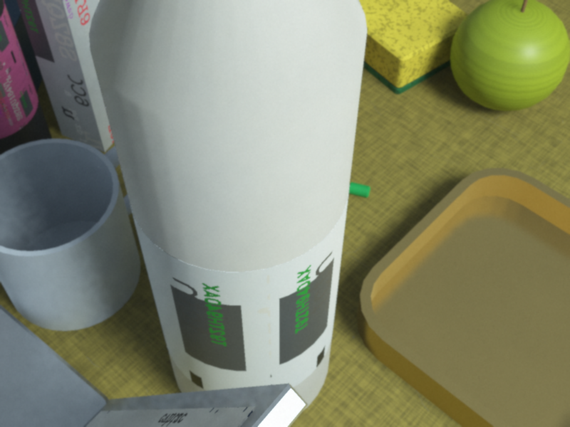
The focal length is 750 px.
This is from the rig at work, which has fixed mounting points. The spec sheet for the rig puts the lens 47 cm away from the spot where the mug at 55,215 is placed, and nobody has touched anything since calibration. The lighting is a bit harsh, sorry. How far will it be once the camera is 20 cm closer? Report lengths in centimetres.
It works out to 27 cm.
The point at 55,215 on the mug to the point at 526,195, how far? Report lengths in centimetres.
Straight line: 30 cm.
